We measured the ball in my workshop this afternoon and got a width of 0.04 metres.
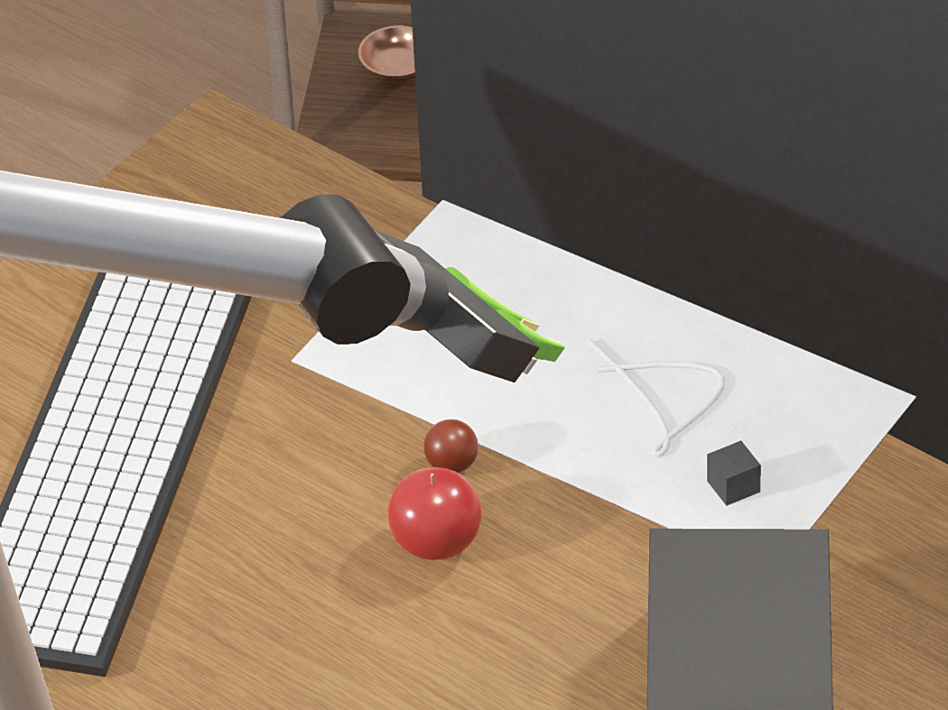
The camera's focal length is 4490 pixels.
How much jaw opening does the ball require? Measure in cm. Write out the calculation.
True span ≈ 4.0 cm (as stated)
No estimate is needed, so the answer is 4.0 cm.
